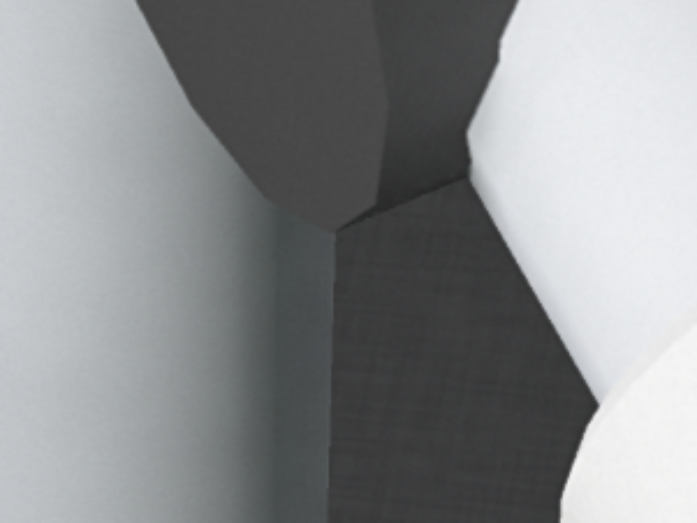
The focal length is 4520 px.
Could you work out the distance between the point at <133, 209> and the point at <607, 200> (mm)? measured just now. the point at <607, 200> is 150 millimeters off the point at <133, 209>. 150
